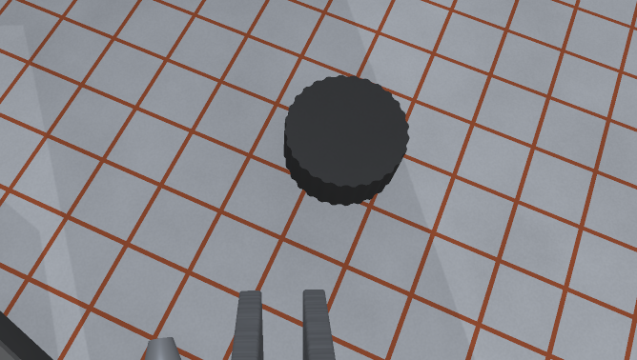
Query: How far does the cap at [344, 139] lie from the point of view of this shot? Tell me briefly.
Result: It's about 171 millimeters away.
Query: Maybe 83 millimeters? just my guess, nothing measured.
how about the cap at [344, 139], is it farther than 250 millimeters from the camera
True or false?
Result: false
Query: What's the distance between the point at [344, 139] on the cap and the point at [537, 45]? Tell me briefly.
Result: About 95 millimeters, straight-line.
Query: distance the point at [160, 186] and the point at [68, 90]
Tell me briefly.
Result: 52 millimeters or so.
